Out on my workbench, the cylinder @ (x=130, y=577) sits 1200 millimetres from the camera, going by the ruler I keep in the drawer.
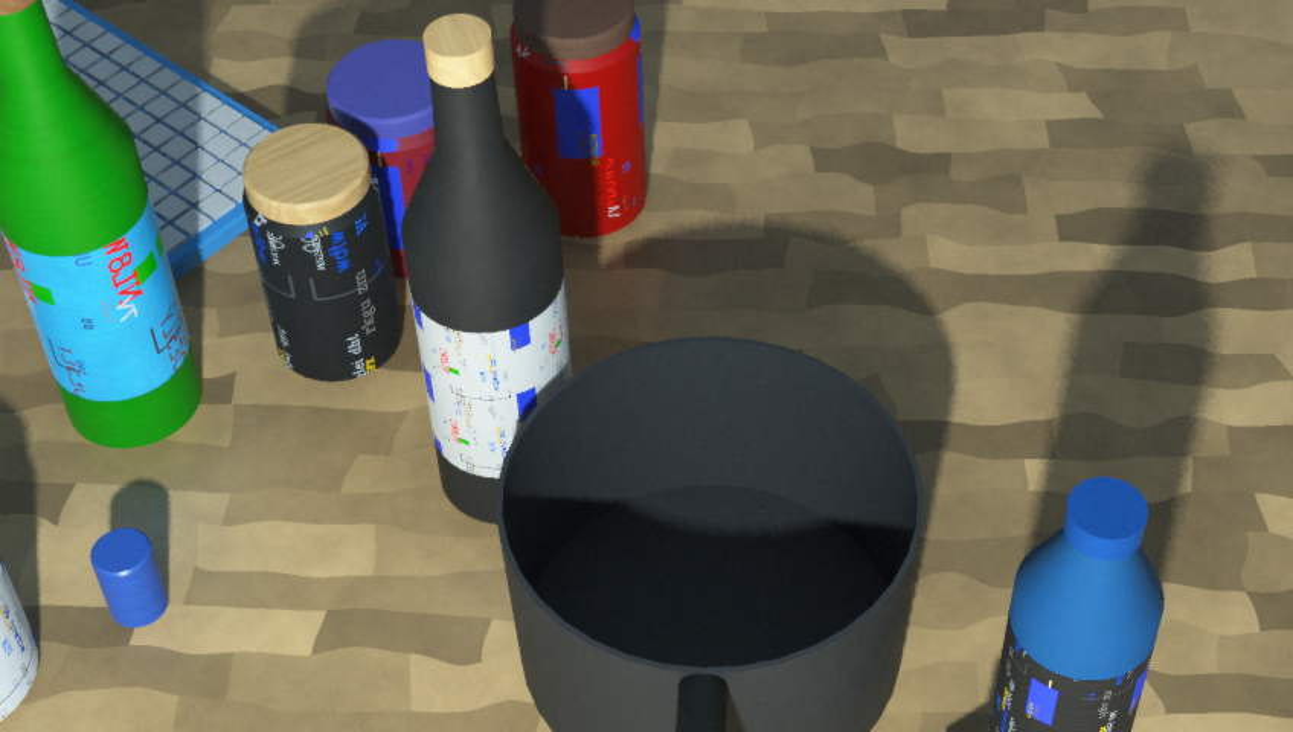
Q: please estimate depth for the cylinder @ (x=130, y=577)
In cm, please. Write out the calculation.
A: Depth = 120.0 cm (as stated)
There's nothing to calculate: the depth is 120.0 cm.
